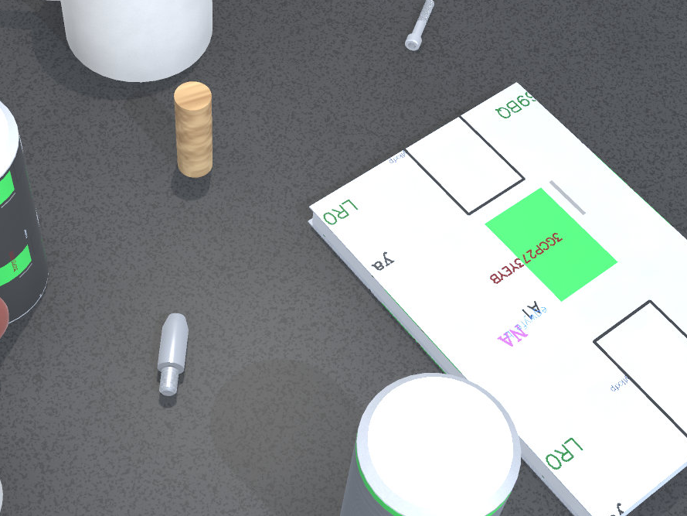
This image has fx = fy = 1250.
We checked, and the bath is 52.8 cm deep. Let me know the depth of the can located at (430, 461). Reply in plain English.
Roughly 49.1 cm.
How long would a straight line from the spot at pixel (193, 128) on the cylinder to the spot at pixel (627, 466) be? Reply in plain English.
About 28.4 cm.
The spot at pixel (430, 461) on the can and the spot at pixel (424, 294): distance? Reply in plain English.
Just about 17.9 cm.
